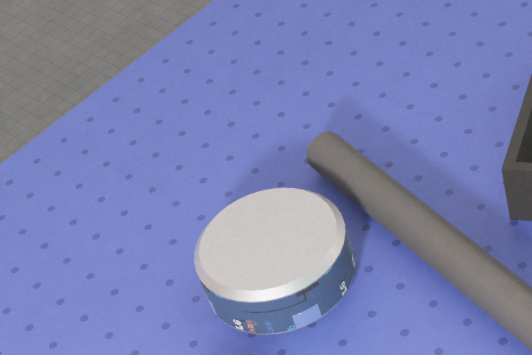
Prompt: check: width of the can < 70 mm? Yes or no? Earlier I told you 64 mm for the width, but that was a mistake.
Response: no

